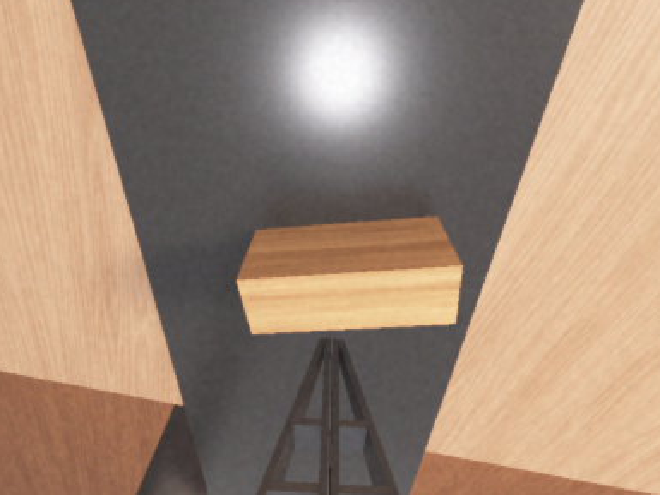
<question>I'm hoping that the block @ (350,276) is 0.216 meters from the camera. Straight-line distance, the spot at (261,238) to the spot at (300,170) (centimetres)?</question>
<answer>around 4.5 cm</answer>
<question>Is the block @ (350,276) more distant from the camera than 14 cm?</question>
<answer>yes</answer>
